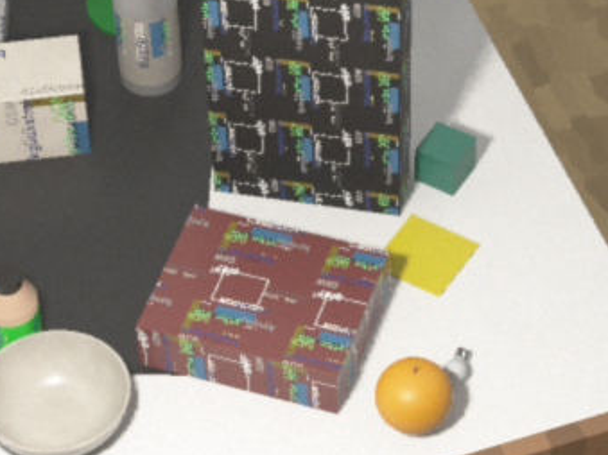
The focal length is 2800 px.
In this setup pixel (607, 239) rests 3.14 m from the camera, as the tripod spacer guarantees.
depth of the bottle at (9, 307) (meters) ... 2.19
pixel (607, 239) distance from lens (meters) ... 3.14
